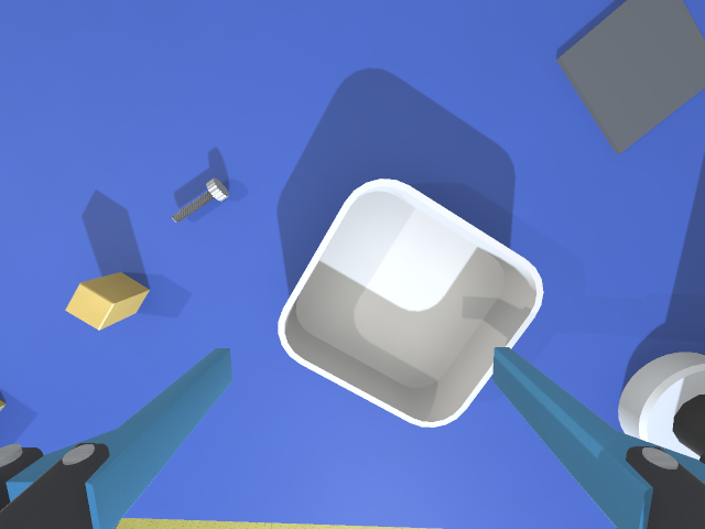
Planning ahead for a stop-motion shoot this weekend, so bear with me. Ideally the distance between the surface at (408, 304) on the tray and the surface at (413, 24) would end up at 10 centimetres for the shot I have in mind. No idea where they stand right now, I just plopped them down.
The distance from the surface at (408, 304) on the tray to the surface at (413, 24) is 19 centimetres.
